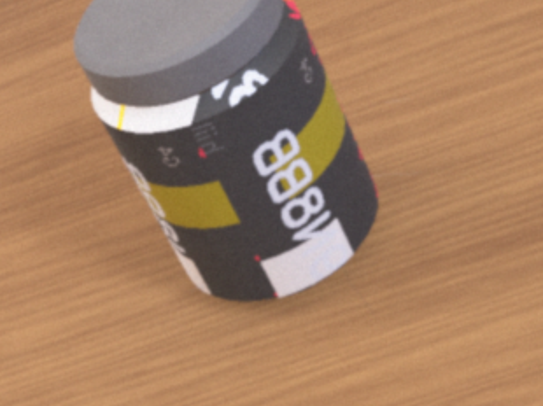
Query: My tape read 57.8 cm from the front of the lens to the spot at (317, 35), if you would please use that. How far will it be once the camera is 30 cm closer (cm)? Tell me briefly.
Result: That comes to 27.8 cm.
